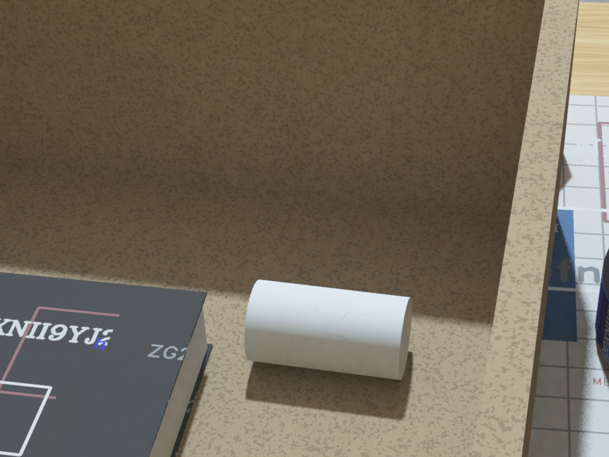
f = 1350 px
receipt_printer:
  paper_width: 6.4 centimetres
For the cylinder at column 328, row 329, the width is 2.9 centimetres.
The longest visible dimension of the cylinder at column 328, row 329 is 5.9 centimetres.
